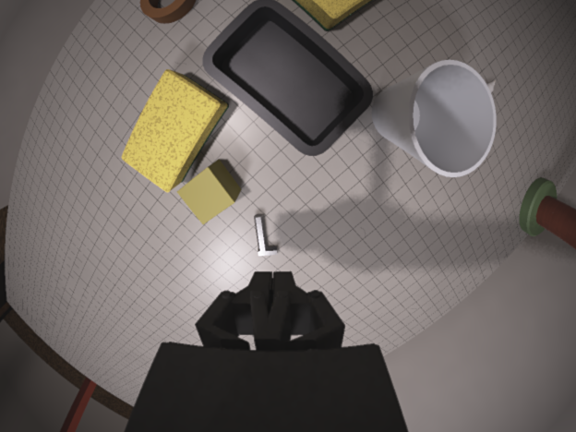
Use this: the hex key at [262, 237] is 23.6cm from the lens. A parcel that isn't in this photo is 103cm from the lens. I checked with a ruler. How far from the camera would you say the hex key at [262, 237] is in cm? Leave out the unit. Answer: 23.6
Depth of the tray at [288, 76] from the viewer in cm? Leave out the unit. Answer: 18.3
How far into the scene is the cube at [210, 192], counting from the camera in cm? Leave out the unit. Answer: 18.8
